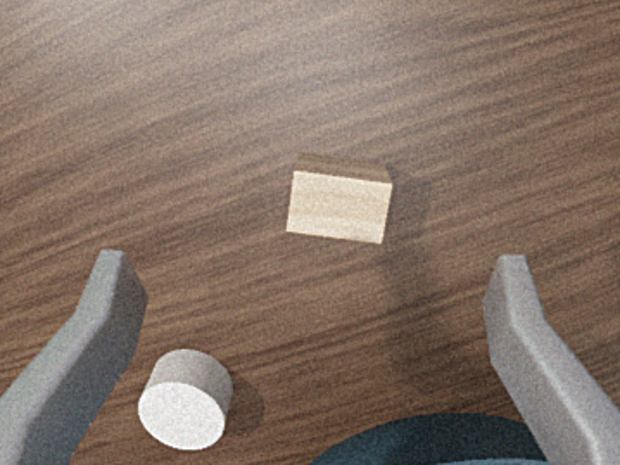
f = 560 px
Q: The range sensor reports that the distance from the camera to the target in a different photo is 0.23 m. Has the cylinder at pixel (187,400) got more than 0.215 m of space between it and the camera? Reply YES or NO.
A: YES.
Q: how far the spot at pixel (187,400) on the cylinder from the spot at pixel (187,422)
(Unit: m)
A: 0.014 m.
